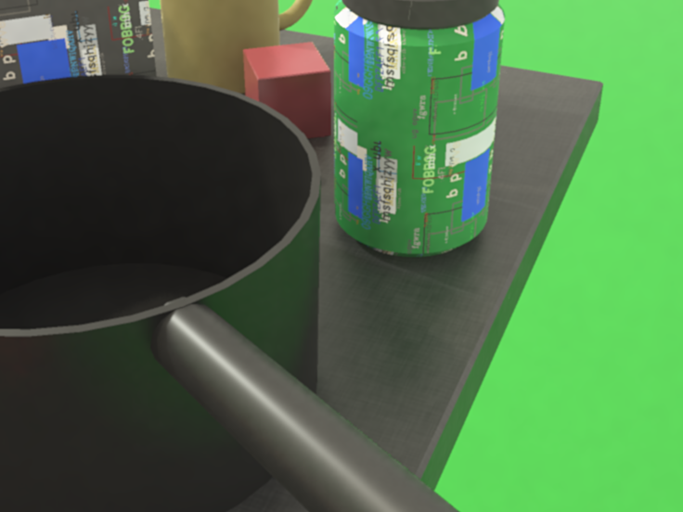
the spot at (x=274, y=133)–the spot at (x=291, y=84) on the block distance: 16.3 cm
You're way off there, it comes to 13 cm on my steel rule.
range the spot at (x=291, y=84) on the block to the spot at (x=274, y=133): 13 cm
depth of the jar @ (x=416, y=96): 35.3 cm
